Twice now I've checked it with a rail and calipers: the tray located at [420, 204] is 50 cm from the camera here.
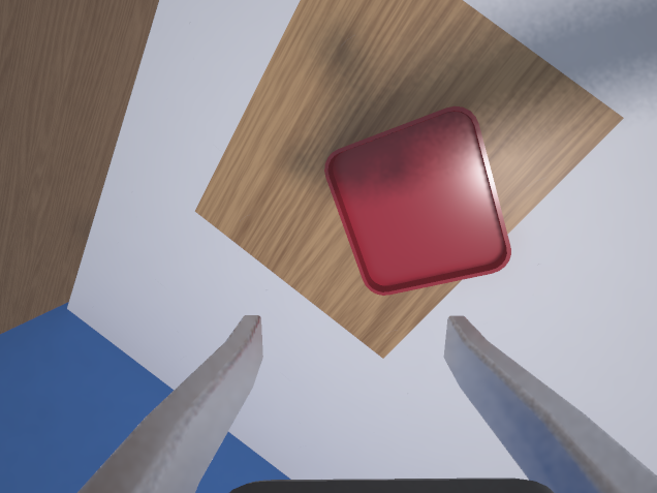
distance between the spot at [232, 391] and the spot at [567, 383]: 57.4 cm
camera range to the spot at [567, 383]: 52.4 cm
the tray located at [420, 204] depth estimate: 50 cm
